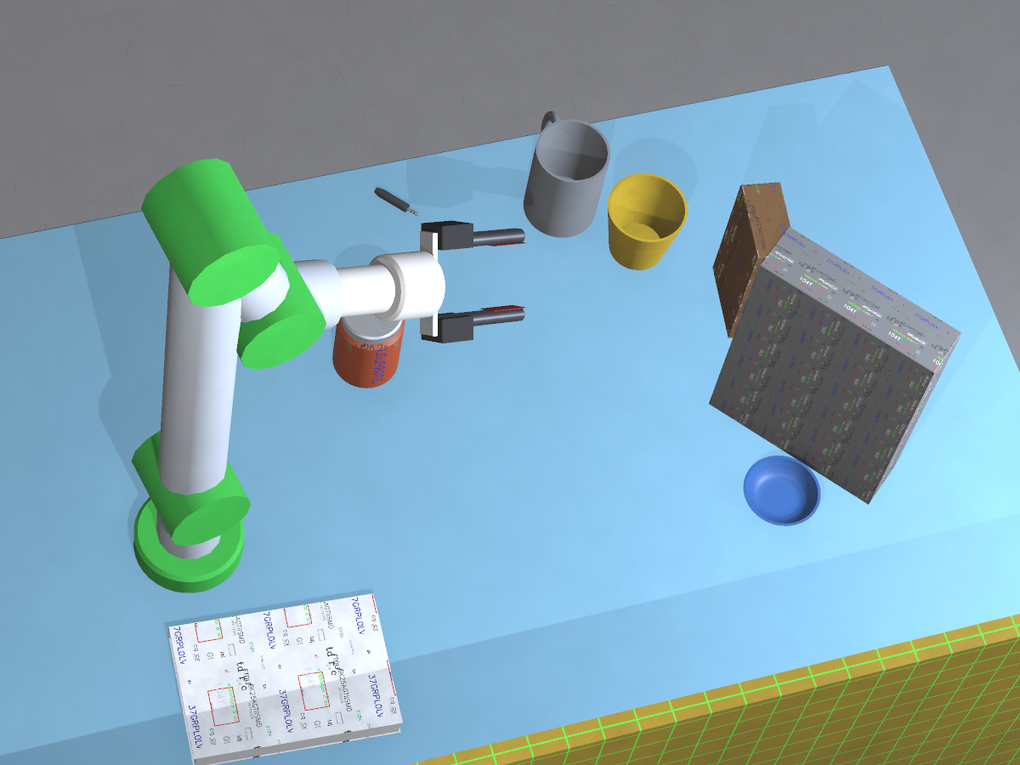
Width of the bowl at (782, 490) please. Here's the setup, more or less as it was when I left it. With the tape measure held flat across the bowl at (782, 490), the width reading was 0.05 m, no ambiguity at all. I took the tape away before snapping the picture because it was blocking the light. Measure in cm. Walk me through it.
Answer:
True size = 5.0 cm (from the question)
So the width is 5.0 cm.
